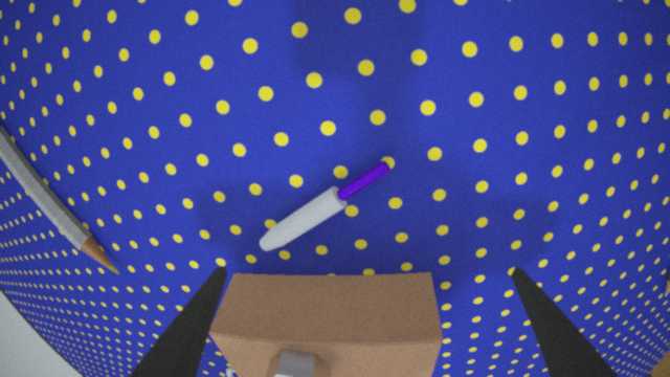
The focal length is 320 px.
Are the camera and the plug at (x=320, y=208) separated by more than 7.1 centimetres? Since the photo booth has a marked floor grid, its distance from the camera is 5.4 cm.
No
